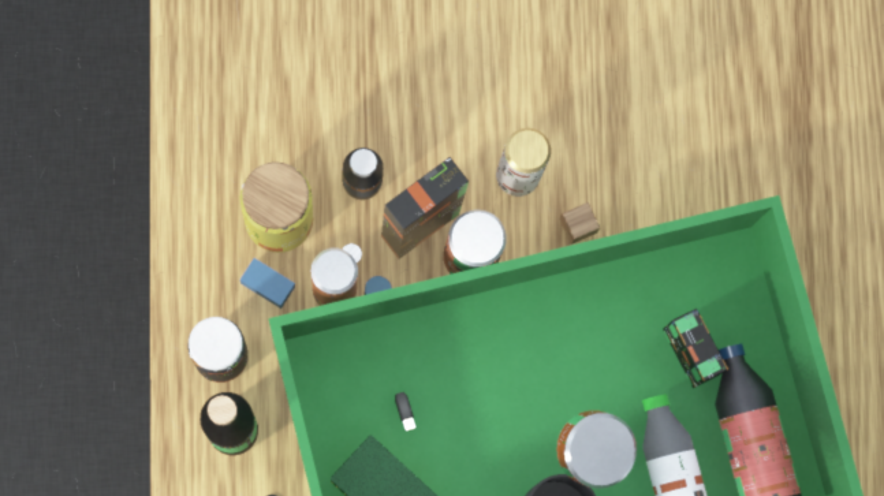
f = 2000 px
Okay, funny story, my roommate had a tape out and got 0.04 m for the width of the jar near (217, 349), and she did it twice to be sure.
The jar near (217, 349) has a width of 0.04 m.
